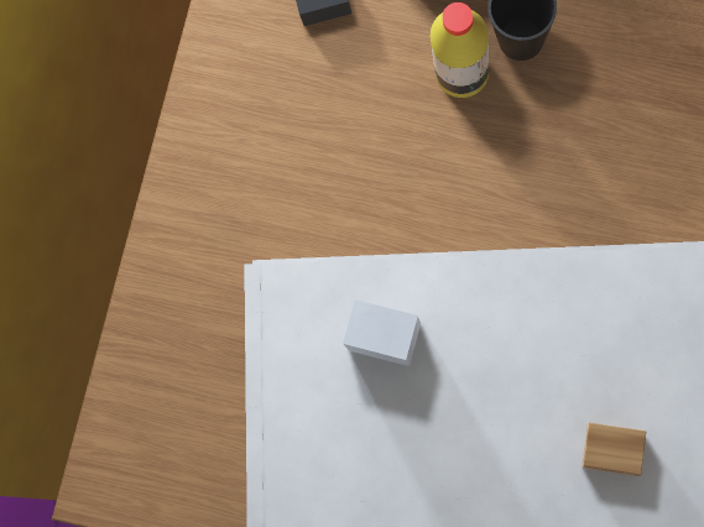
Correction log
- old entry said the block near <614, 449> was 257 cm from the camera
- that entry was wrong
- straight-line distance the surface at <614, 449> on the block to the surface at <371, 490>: 21 cm
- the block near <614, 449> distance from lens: 126 cm
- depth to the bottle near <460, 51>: 152 cm
